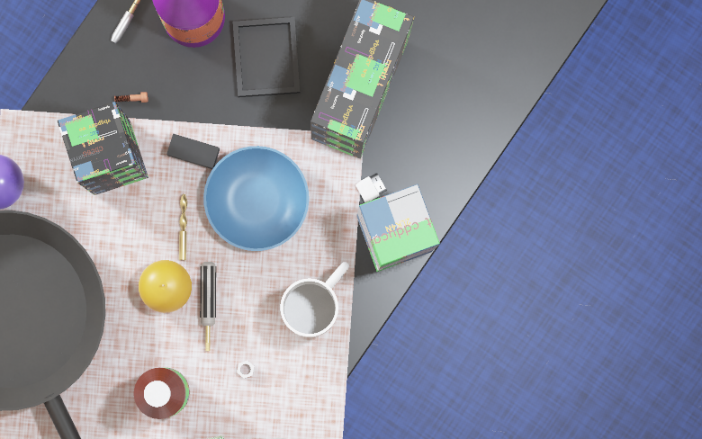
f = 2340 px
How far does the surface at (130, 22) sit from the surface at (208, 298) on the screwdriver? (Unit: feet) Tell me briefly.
I'd say 1.1ft.
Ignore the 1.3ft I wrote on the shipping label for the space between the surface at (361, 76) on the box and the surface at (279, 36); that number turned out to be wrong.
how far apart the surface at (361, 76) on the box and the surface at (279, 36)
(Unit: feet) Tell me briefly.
The distance is about 0.8ft.
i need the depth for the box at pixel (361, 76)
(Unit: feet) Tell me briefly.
The box at pixel (361, 76) sits about 8.6ft away.
